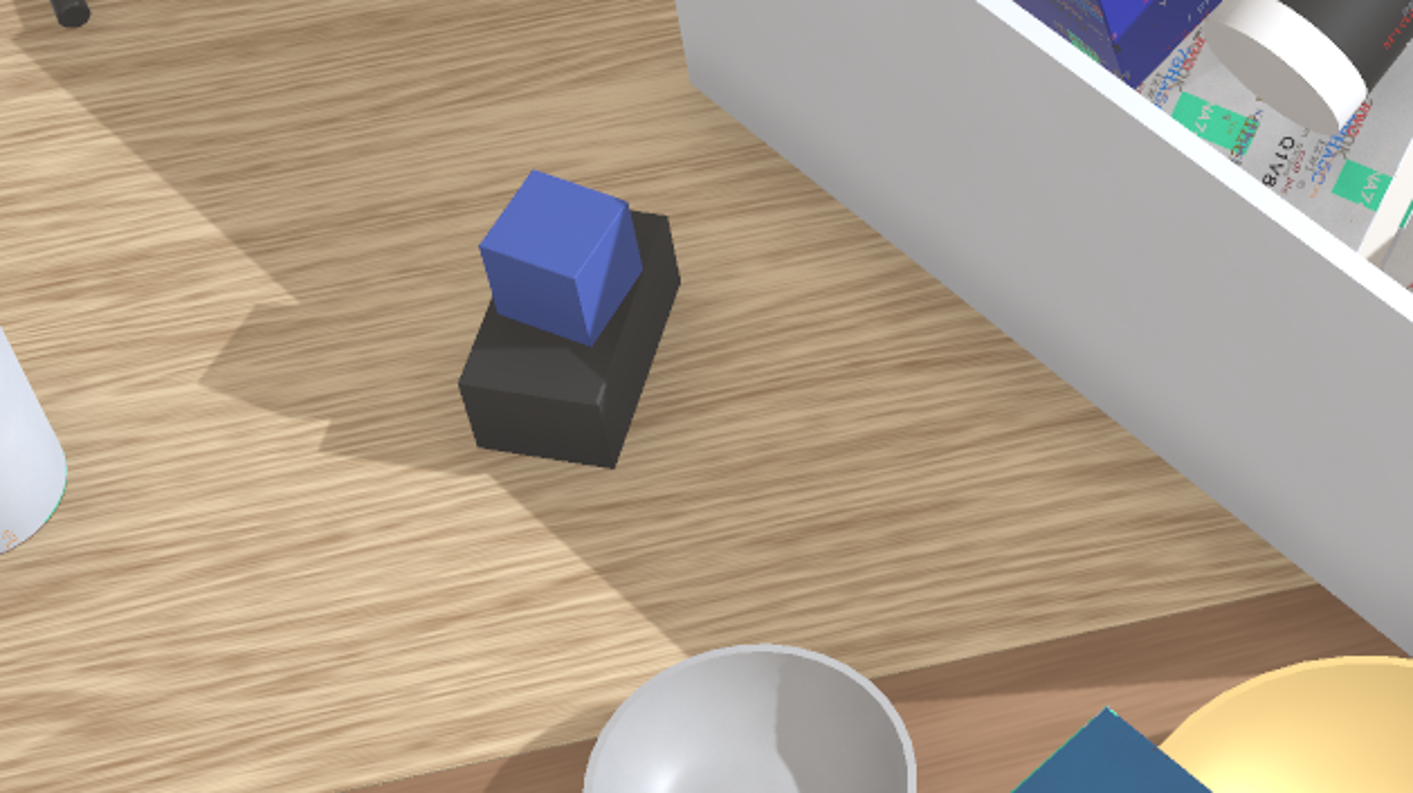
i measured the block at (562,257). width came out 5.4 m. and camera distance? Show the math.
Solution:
5.4 m can't be right, so I'll go by the picture.
True size ≈ 5.4 cm
Edges: (489, 231), (633, 282)
Size in the image = sqrt((633 - 489)^2 + (282 - 231)^2) = 153 px
Focal length ≈ 3080 px
Distance from the camera = focal length * true size / size in the image = 3080 * 5.4 / 153 = 108.7 cm
